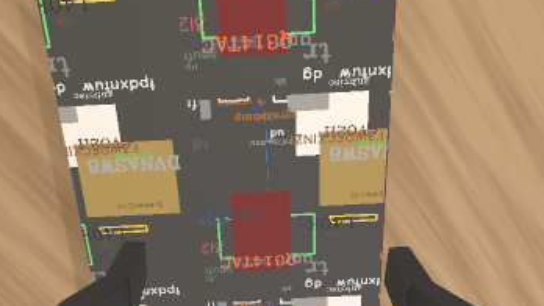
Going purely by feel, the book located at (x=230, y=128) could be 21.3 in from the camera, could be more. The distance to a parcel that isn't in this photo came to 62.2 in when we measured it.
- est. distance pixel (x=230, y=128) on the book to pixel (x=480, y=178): 4.7 in
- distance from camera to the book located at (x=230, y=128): 8 in
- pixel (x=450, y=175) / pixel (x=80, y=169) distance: 6.5 in
